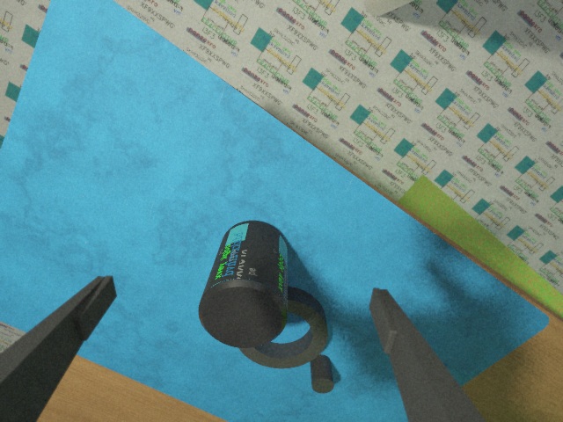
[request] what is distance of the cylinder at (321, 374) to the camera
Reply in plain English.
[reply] That's 40.8 centimetres.
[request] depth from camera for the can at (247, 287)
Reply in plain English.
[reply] The can at (247, 287) sits about 25.3 centimetres away.
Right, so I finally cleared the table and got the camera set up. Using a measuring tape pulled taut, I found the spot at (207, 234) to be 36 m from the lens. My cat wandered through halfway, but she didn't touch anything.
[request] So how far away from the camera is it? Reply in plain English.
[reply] It looks closer to 36 centimetres, so I'd double-check that 36 m.
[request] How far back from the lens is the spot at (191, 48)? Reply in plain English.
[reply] Roughly 110.5 centimetres from the viewpoint.
